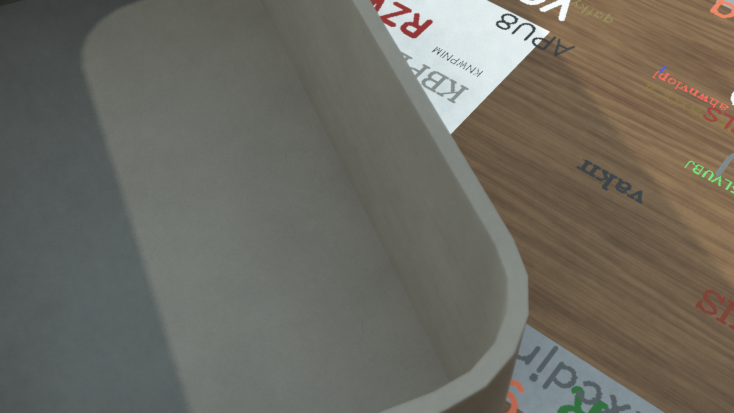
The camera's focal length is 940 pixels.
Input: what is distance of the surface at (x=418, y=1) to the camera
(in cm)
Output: 38 cm
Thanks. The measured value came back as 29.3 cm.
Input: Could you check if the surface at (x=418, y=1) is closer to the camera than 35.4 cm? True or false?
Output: true
